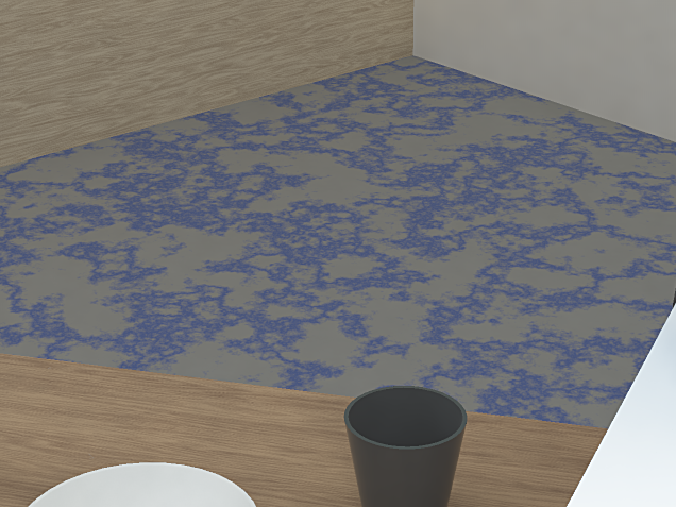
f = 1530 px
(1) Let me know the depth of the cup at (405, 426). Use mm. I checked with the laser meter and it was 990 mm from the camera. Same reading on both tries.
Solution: 990 mm
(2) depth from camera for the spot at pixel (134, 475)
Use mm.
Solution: 971 mm
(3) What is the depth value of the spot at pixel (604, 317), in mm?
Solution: 2563 mm
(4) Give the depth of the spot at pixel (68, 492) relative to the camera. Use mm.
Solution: 953 mm
